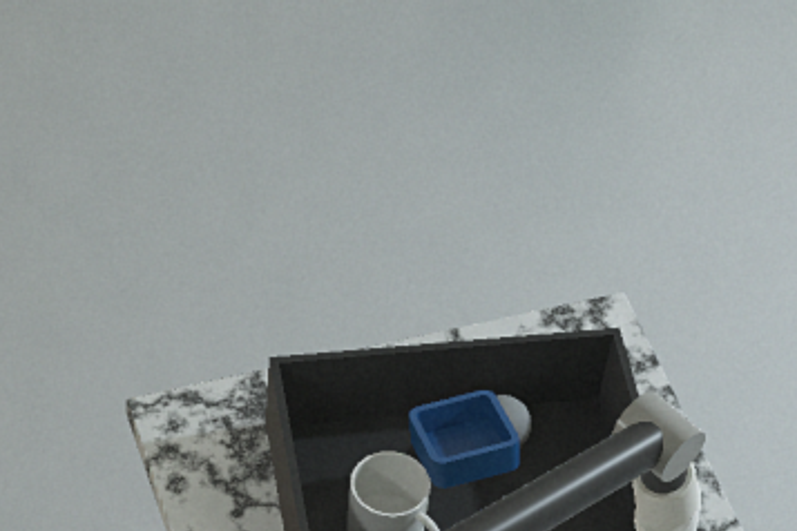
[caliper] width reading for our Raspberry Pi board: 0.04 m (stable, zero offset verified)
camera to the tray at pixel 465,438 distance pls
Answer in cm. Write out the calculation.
Actual size ≈ 11.2 cm
Opposite edges: (416, 451), (511, 426)
Size in the image = √((511 - 416)² + (451 - 426)²) = 98 px
Focal length ≈ 2490 px
Depth = focal length · actual size / size in the image = 2490 · 11.2 / 98 = 284.6 cm
